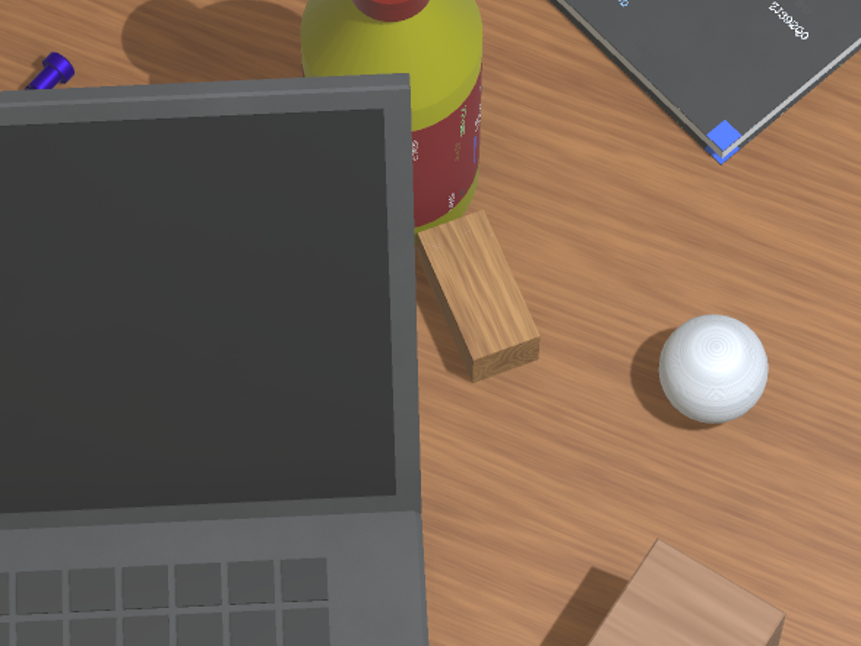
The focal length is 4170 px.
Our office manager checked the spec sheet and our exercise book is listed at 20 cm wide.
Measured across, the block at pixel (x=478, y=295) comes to 3 cm.
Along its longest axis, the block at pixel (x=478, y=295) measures 6 cm.
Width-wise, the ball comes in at 4 cm.
